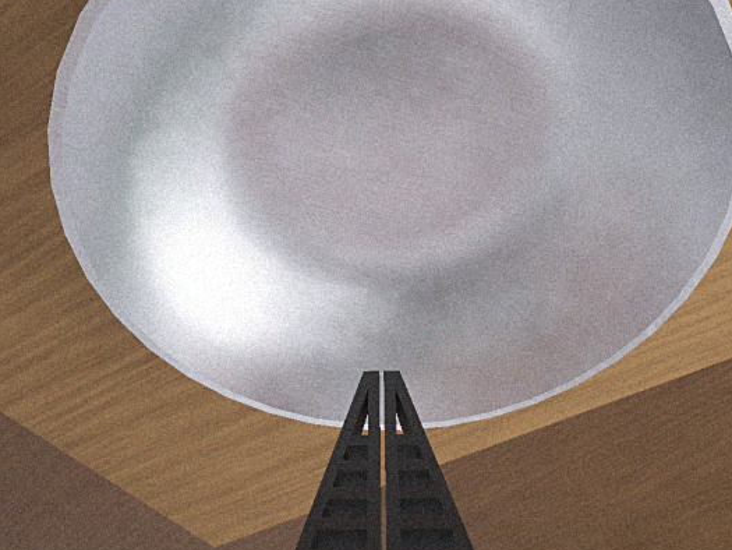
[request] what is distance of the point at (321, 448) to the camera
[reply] approx. 0.306 m
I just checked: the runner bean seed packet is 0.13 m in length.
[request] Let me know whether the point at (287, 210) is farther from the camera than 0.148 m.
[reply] yes
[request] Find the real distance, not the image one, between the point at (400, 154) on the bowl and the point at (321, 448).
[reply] approx. 0.157 m
